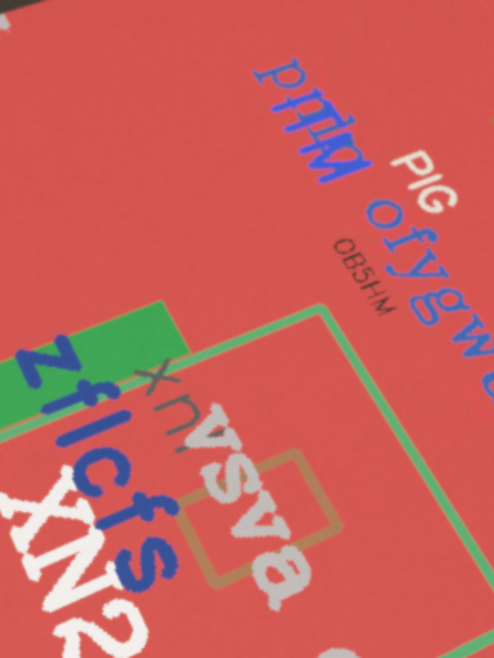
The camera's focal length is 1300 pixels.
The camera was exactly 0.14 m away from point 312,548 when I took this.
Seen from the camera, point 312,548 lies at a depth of 0.14 m.
